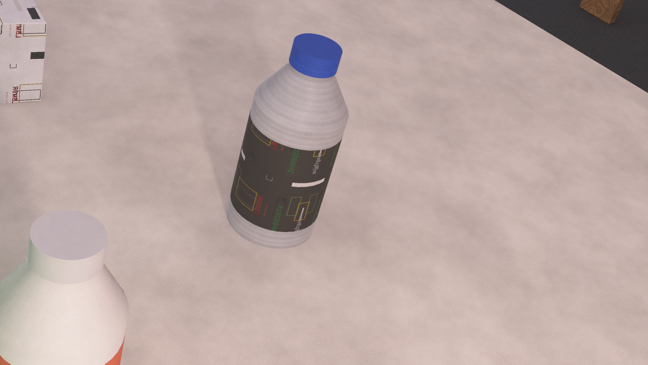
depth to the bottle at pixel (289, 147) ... 54.6 cm
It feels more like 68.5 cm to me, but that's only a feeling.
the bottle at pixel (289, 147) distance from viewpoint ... 54.6 cm
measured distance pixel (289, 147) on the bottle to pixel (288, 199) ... 4 cm
